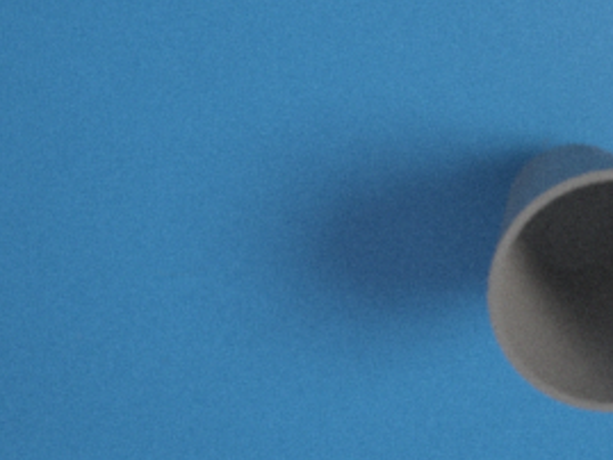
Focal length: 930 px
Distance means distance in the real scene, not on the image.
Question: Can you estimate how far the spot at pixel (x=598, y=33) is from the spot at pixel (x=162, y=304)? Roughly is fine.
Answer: 21 cm

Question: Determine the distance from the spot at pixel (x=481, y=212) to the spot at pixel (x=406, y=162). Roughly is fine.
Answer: 4 cm

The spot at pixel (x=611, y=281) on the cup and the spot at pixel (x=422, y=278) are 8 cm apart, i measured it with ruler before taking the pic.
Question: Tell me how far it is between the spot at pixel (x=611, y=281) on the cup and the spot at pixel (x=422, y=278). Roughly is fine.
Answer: 8 cm

